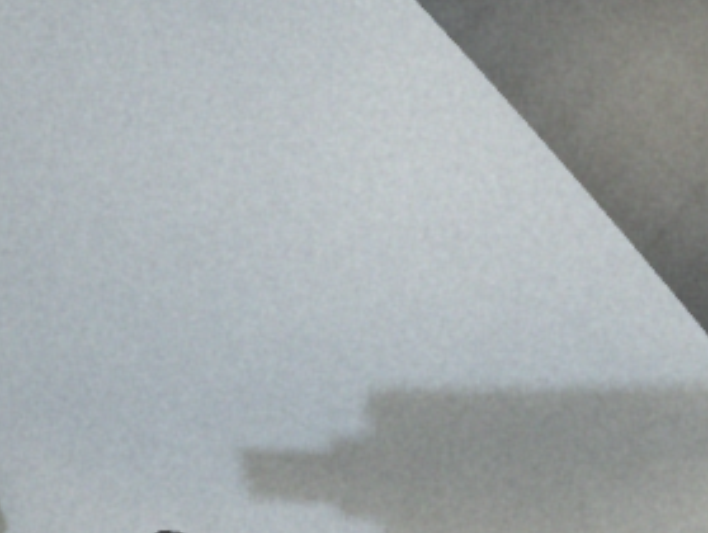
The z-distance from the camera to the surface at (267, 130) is 11.8 cm.
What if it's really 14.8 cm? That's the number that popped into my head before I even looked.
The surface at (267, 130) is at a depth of 11.8 cm.
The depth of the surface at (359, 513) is 14.3 cm.
